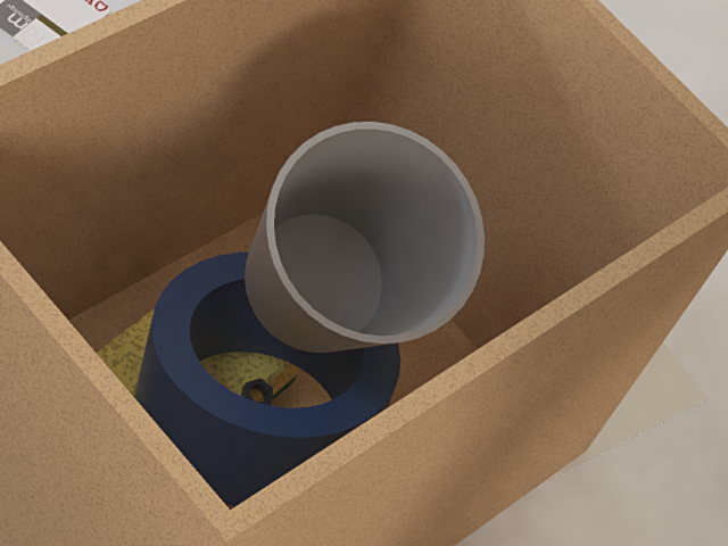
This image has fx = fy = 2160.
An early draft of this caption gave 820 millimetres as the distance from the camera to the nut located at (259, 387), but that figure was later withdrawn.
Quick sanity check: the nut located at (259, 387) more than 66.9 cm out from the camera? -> Yes
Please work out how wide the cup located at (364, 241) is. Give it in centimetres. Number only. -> 9.5
